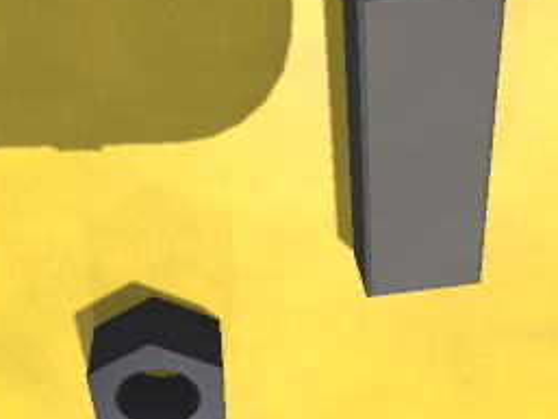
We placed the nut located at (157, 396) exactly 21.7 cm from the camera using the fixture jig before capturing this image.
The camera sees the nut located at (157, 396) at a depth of 21.7 cm.
